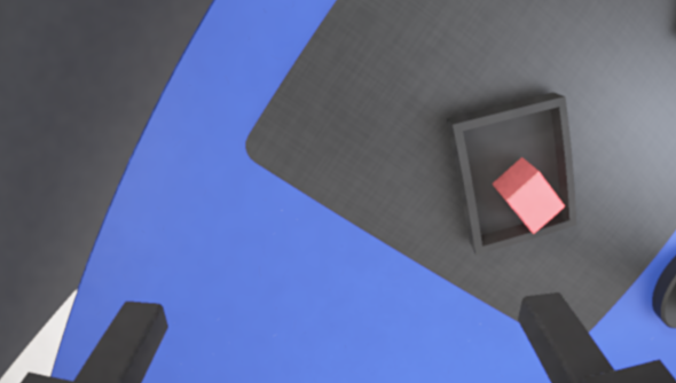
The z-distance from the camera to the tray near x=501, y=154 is 11.8 inches.
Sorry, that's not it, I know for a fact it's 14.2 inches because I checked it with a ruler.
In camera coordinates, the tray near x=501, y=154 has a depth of 14.2 inches.
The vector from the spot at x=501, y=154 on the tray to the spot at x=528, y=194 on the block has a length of 1.8 inches.
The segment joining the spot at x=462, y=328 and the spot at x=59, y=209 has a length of 37.7 inches.
